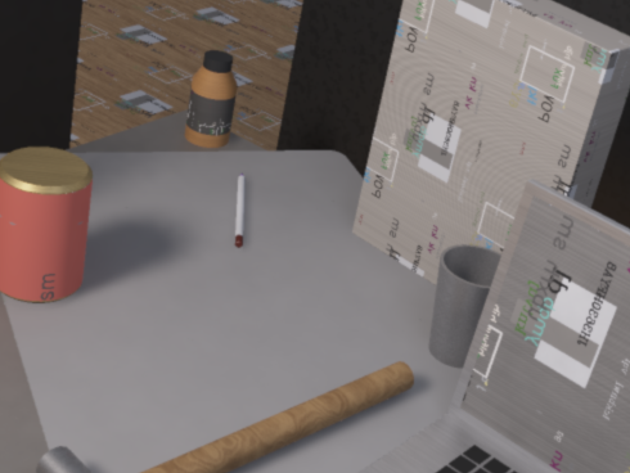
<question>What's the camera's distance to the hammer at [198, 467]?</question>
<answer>86 centimeters</answer>
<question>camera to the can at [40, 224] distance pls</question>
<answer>99.1 centimeters</answer>
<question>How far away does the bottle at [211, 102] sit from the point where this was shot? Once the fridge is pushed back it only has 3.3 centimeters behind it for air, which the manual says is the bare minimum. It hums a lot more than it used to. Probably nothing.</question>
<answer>130.5 centimeters</answer>
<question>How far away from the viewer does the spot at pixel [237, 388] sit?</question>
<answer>97.9 centimeters</answer>
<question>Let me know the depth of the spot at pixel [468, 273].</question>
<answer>106.7 centimeters</answer>
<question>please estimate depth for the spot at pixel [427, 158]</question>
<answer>113.1 centimeters</answer>
